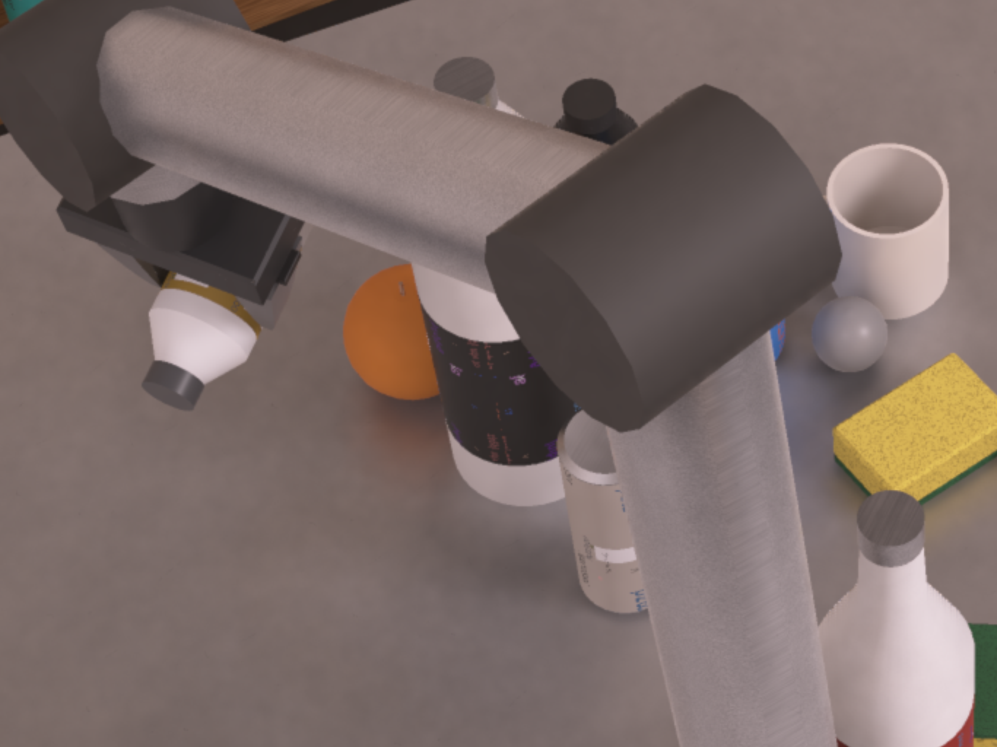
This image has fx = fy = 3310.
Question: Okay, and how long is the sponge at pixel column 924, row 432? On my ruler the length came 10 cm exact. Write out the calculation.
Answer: Actual size ≈ 10.0 cm (your figure)
So the length is 10.0 cm.
